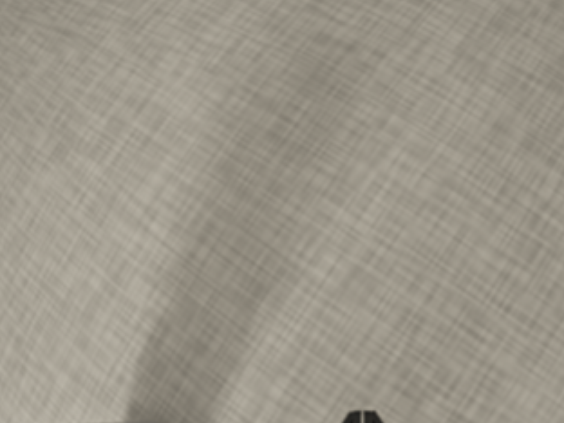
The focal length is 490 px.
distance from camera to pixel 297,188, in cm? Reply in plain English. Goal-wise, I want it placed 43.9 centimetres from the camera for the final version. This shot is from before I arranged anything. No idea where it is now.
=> It's 31.4 centimetres away.
